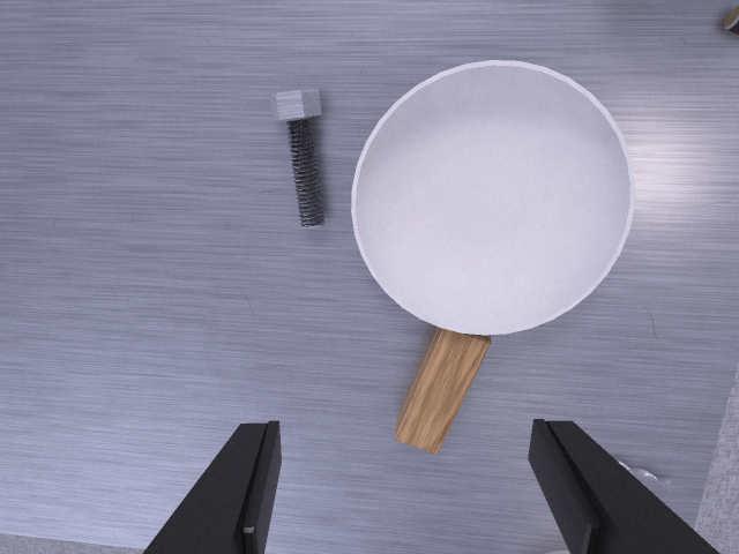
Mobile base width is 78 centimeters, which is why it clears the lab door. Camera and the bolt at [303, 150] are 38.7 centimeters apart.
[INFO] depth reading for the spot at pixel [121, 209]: 44.3 centimeters
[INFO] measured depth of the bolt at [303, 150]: 38.7 centimeters
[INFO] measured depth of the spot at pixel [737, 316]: 40.8 centimeters
